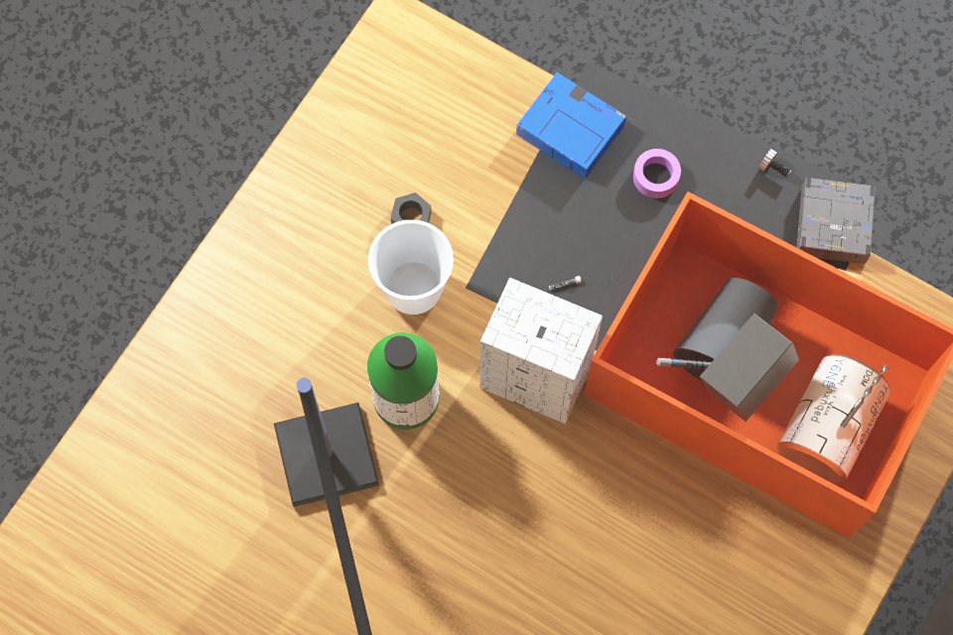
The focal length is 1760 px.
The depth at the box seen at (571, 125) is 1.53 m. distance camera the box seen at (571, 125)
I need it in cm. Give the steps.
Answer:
Distance = 153.0 cm (from the question)
Answer: 153.0 cm
